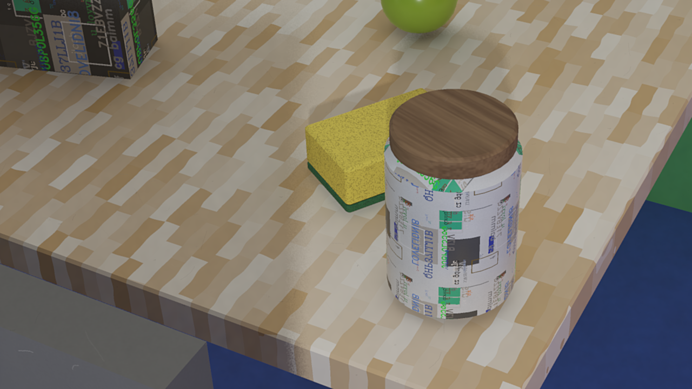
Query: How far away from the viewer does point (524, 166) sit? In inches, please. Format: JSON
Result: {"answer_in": 34.1}
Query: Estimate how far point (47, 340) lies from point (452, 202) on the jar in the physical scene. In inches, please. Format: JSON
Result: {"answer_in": 15.2}
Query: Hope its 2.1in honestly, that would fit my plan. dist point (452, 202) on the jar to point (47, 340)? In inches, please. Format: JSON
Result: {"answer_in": 15.2}
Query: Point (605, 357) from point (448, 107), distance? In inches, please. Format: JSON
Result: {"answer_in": 48.7}
